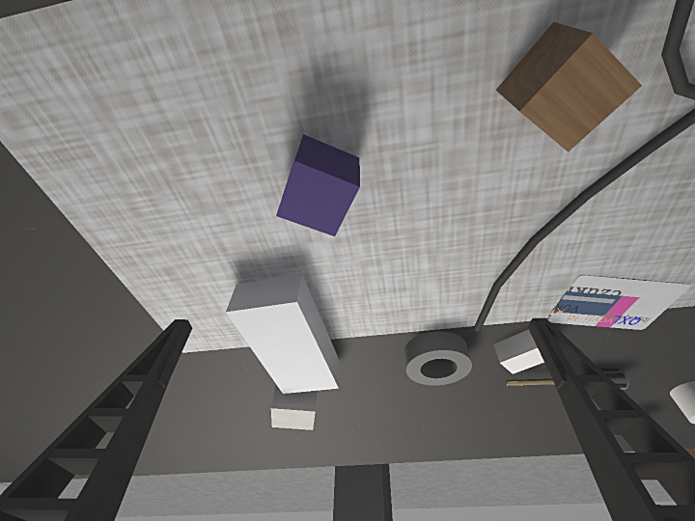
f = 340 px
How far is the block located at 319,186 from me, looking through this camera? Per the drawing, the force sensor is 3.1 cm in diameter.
16.5 cm
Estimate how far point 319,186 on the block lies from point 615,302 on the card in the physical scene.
25.1 cm
